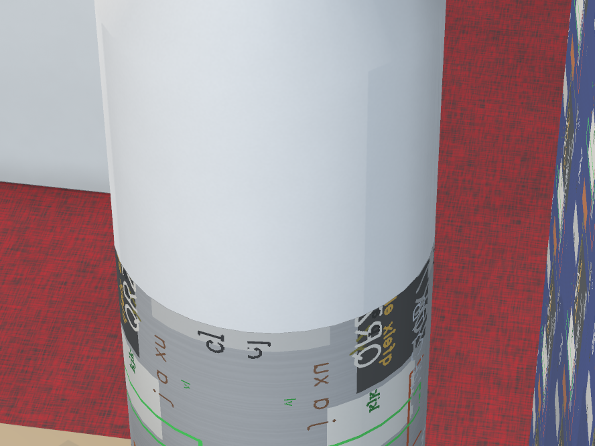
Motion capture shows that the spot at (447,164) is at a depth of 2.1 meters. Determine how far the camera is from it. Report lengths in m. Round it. 2.1
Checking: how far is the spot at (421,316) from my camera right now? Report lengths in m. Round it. 0.63
